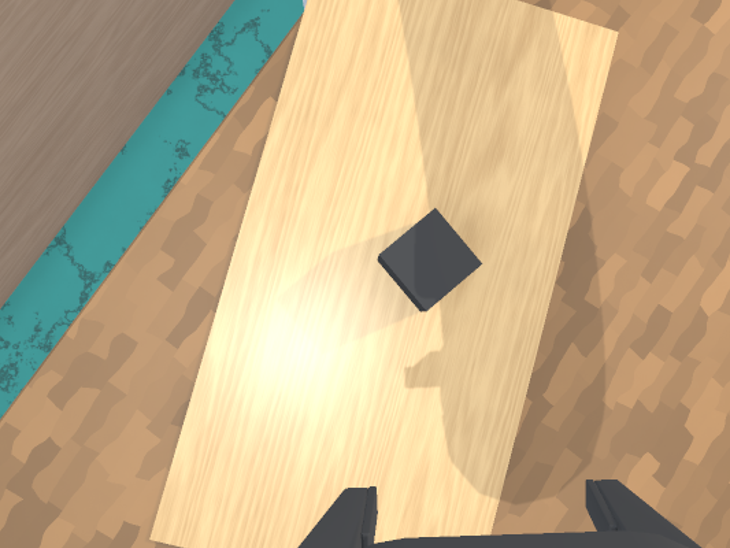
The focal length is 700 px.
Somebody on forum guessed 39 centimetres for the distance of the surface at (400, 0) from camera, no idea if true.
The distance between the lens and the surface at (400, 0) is 50 centimetres.
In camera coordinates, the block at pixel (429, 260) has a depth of 44 centimetres.
